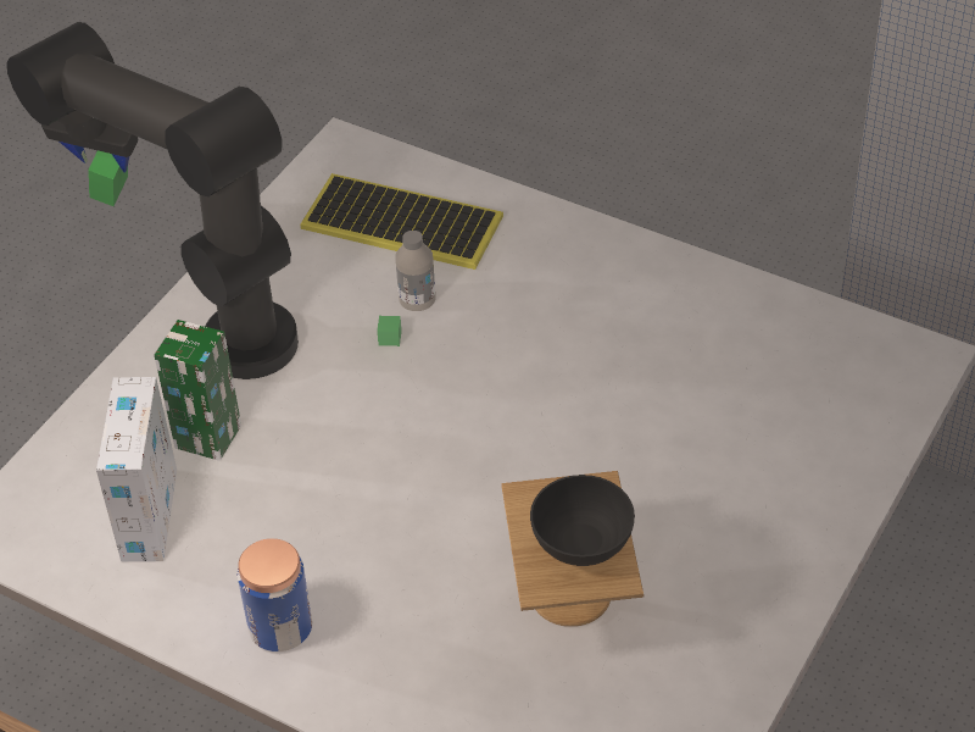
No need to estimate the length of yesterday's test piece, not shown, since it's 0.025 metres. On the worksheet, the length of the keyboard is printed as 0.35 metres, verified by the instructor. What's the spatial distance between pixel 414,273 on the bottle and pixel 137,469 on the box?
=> 0.7 metres
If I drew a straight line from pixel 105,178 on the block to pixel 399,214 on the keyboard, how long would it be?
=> 0.55 metres
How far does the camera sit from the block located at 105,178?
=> 3.57 metres
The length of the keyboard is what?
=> 0.35 metres
